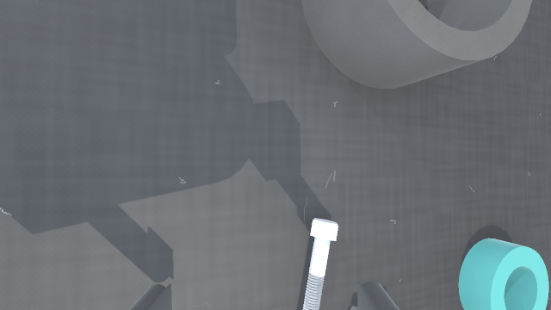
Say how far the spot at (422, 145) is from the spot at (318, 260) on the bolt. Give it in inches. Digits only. 3.8
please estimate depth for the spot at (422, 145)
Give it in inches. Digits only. 6.6
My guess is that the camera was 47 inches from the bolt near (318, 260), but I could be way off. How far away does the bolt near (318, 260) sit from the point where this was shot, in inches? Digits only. 5.2
